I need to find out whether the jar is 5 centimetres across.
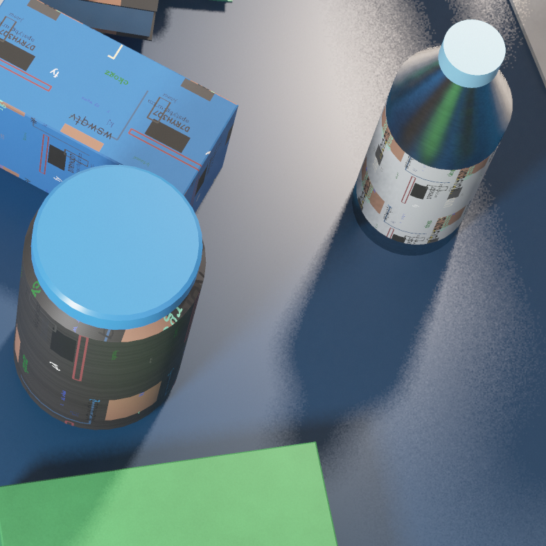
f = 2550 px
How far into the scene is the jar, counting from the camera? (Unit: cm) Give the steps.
True span ~ 8.4 cm
Opposite edges: (19, 287), (196, 307)
Span in pixels = sqrt((196 - 19)**2 + (307 - 287)**2) = 178 px
Depth = focal length * true span / span in pixels = 2550 * 8.4 / 178 = 120.3 cm
